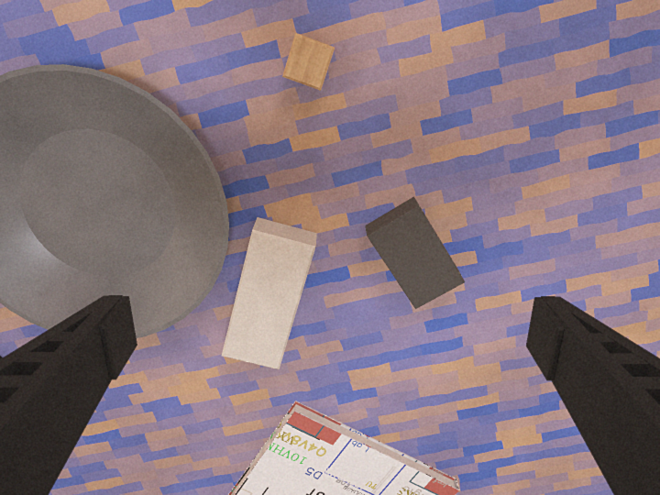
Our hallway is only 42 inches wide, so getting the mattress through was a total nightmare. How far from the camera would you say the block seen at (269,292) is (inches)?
12.6
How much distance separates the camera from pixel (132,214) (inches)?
12.7
